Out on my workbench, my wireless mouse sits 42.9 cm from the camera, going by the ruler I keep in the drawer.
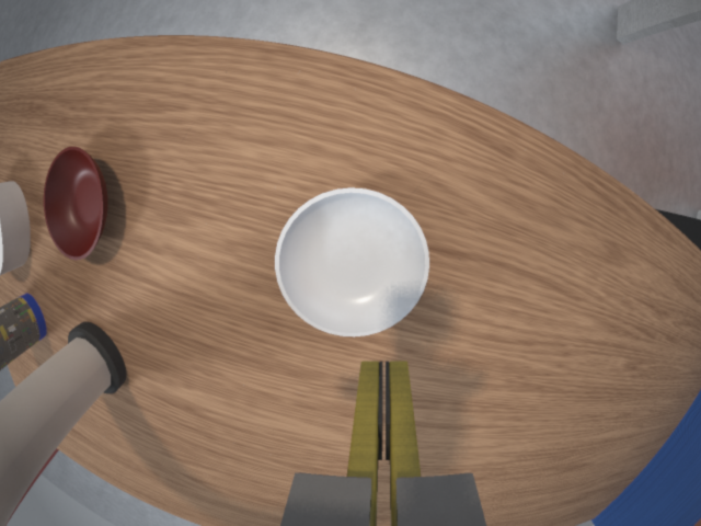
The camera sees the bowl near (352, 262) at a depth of 23.2 cm.
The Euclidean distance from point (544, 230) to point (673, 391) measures 52.9 cm.
